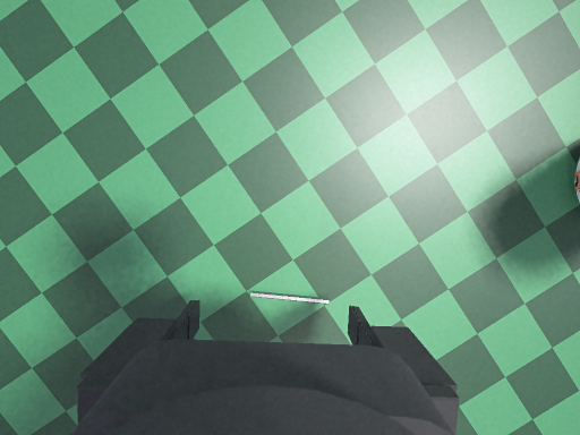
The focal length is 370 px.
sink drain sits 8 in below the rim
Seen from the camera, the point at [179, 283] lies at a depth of 7.7 in.
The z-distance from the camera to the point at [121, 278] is 7.7 in.
